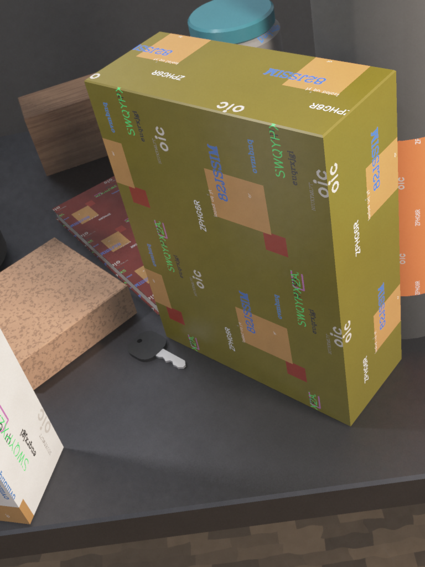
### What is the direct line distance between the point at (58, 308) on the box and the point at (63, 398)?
6.8 centimeters

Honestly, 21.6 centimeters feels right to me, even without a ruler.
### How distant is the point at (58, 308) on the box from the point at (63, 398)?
6.8 centimeters

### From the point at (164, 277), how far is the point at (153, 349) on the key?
6.8 centimeters

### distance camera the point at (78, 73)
113.6 centimeters

